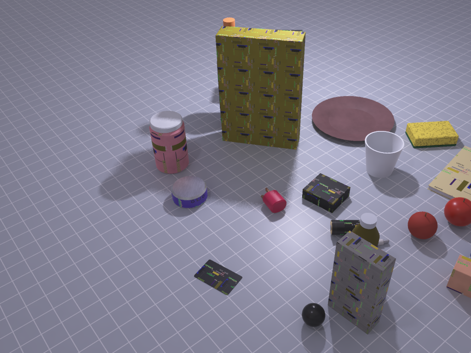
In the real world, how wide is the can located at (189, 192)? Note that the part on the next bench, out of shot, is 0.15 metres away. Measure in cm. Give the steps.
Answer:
Depth ≈ 114.9 cm
Opposite edges: (171, 192), (207, 192)
Span in pixels = 207 - 171 = 36 px
Focal length ≈ 490 px
Real span = depth × span in pixels / focal length = 114.9 × 36 / 490 = 8.4 cm
